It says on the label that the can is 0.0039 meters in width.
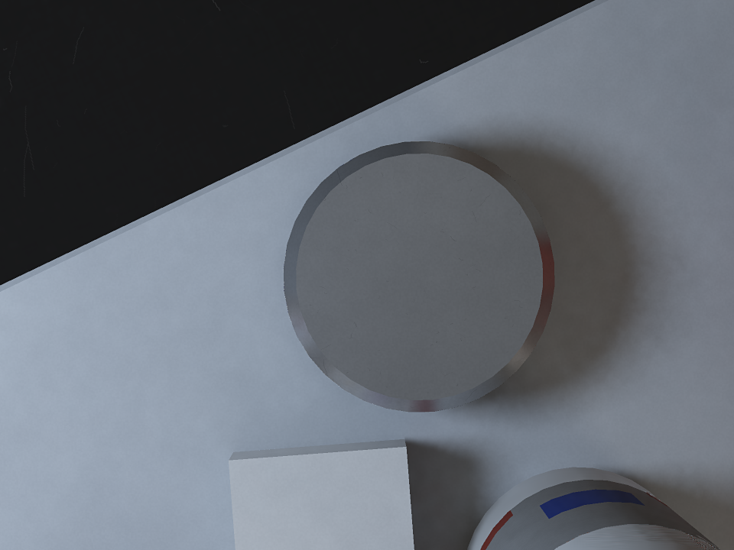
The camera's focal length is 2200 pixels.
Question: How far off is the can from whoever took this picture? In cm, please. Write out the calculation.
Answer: 0.0039 meters can't be right, so I'll go by the picture.
Physical span ≈ 8.4 cm
Edges: (284, 276), (553, 276)
Span in the image = 553 - 284 = 269 px
Distance = focal length × physical span / span in the image = 2200 × 8.4 / 269 = 68.7 cm
